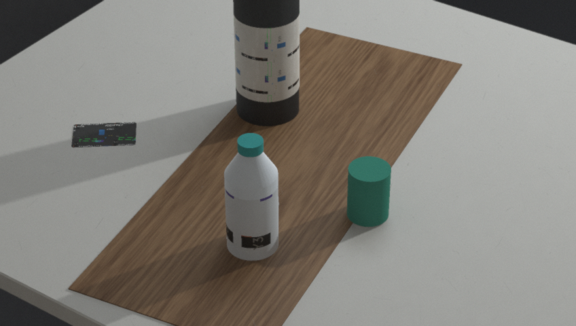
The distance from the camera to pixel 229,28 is 2 m.
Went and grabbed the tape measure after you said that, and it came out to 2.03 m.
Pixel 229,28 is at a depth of 2.03 m.
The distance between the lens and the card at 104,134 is 1.8 m.
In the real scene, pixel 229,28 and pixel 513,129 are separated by 0.49 m, point to point.
